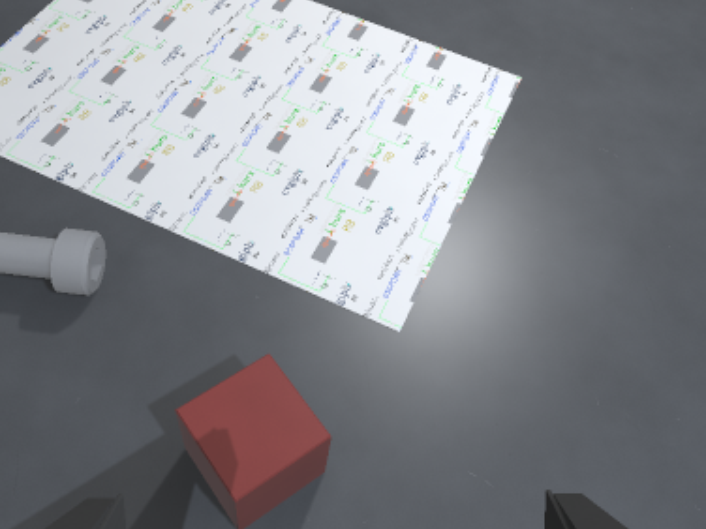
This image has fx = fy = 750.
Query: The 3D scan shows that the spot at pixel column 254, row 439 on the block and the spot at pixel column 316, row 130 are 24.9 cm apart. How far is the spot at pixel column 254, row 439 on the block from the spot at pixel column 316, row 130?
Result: 24.9 cm
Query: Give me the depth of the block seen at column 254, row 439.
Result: 33.5 cm
